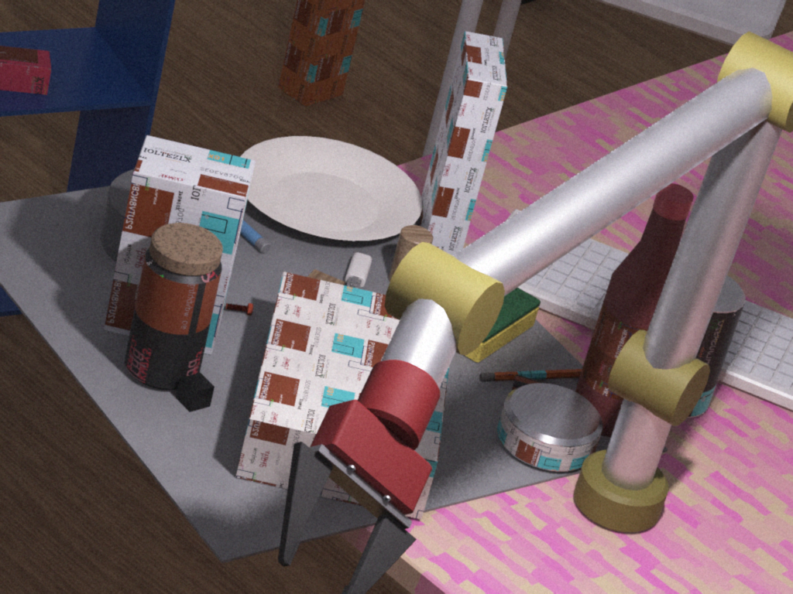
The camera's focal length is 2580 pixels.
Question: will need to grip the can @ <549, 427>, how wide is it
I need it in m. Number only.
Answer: 0.08

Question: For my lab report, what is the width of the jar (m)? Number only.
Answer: 0.06

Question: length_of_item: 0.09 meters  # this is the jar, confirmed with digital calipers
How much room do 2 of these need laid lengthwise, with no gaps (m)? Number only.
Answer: 0.18

